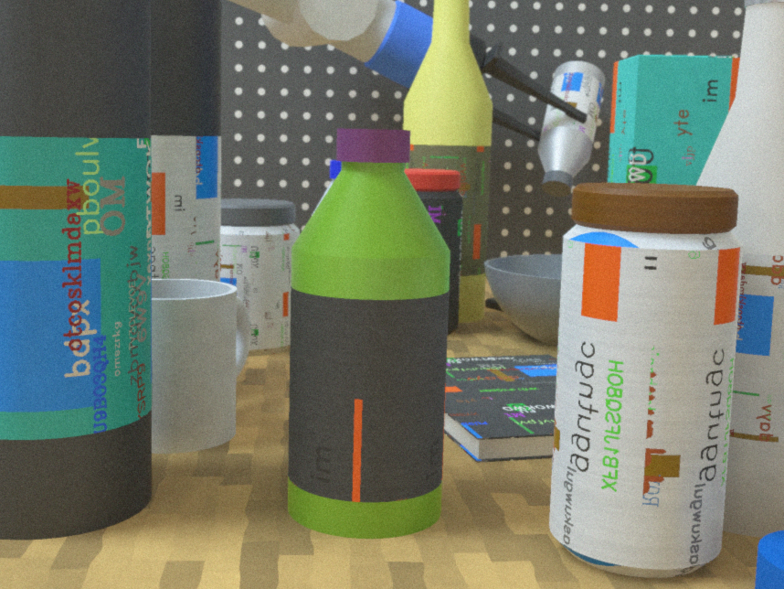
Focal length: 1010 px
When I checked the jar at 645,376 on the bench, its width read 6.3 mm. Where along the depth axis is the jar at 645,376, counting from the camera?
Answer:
35.6 cm or so.
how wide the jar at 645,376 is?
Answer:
6.3 mm can't be right. It looks like about 6.3 cm.
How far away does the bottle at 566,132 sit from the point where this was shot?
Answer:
Around 103.8 cm.
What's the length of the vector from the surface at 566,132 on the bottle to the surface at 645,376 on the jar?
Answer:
I'd say 71.4 cm.
